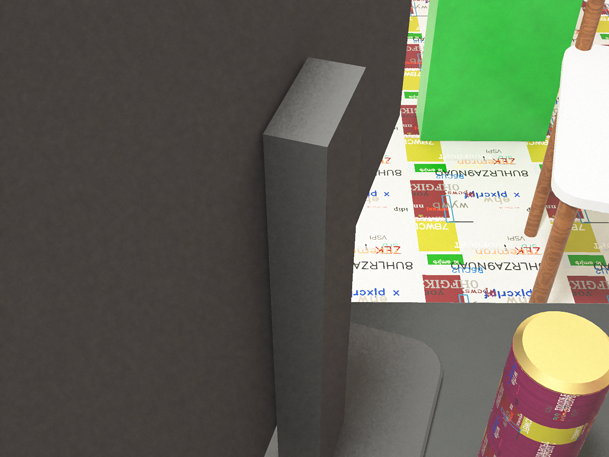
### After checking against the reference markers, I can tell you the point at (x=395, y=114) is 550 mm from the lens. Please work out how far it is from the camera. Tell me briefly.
550 mm, going by the figure you gave.

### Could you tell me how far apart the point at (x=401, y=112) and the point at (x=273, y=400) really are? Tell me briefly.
Straight line: 1475 mm.

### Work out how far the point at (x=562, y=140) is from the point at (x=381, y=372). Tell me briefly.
I get 681 mm.

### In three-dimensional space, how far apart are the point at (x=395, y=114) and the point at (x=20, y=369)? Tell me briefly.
It comes to 431 mm.

